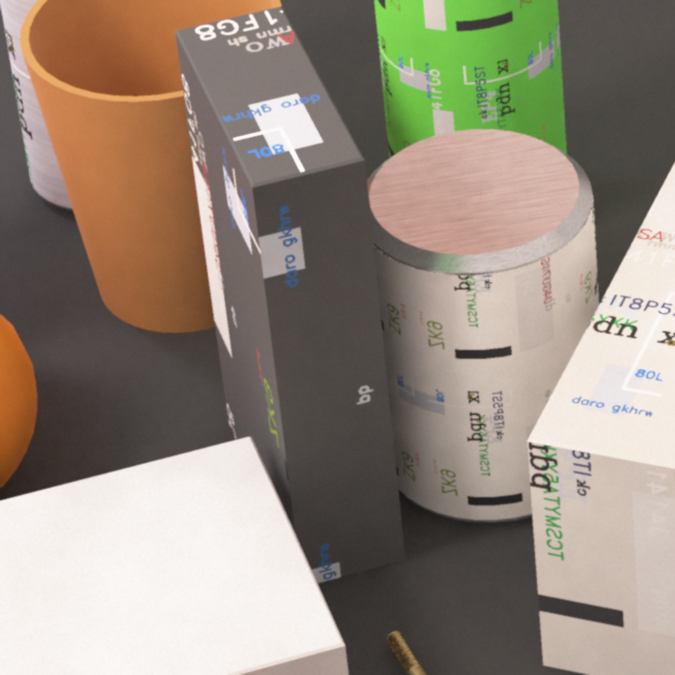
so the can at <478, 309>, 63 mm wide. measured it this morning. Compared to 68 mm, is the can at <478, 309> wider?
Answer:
no
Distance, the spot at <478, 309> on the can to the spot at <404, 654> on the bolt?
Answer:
104 mm
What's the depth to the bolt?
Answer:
1113 mm
